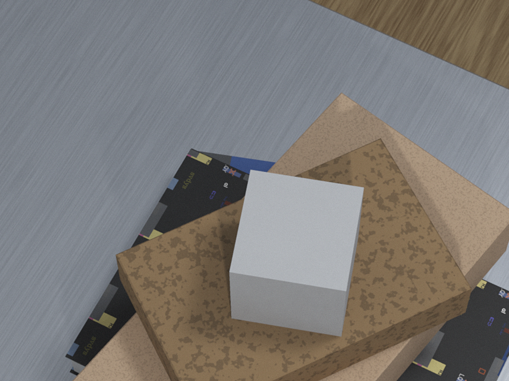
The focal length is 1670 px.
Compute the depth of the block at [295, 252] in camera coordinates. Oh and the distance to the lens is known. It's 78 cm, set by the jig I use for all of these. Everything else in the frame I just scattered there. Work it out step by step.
Distance from the camera = 78.0 cm, as given
There's nothing to calculate: the depth is 78.0 cm.
